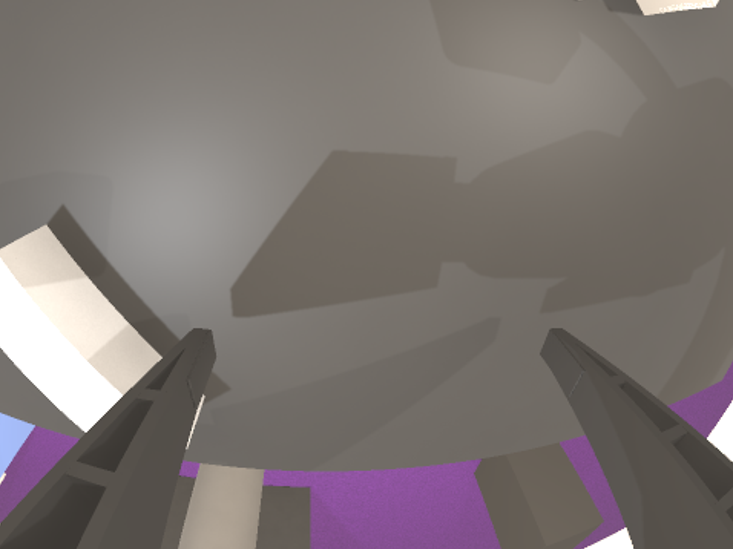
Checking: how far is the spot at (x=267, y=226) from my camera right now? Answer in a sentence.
Measured from the camera, the spot at (x=267, y=226) is 93mm away.

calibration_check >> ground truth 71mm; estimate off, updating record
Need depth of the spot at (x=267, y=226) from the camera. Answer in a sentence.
The spot at (x=267, y=226) is at a depth of 71mm.

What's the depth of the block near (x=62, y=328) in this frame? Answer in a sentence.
The distance from the camera to the block near (x=62, y=328) is 54mm.

